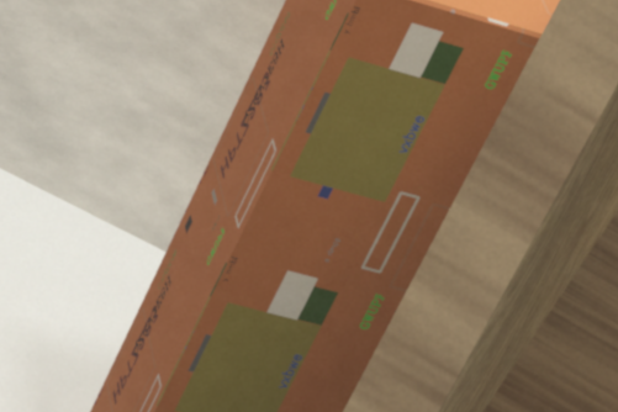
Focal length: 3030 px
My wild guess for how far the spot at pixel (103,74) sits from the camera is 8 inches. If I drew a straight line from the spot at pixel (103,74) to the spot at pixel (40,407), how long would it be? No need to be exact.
69 inches
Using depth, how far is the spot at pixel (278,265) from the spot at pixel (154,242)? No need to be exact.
65 inches
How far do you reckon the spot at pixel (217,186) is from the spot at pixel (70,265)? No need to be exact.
6 inches
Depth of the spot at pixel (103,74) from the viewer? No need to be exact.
98 inches
